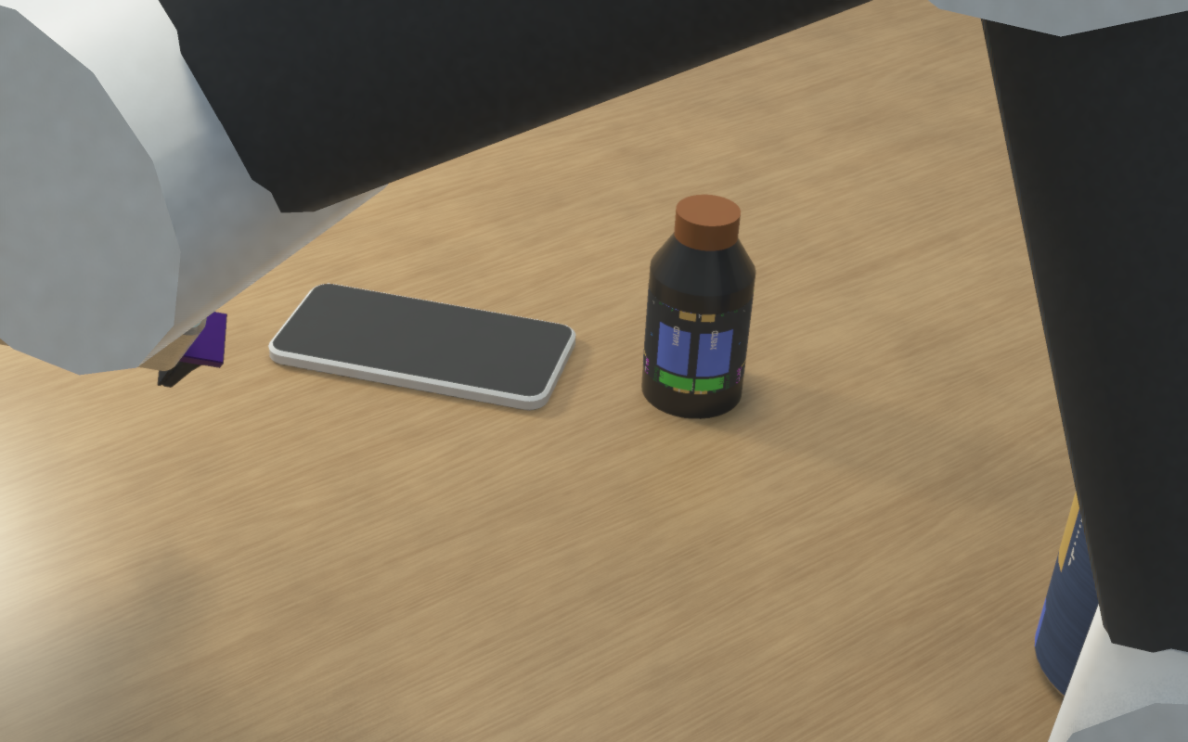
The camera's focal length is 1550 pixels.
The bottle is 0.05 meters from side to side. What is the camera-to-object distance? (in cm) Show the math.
True size = 5.0 cm (your figure)
Endpoints: (647, 301), (751, 311)
Size in the image = √((751 - 647)² + (311 - 301)²) = 104 px
Distance from the camera = focal length × true size / size in the image = 1550 × 5.0 / 104 = 74.5 cm
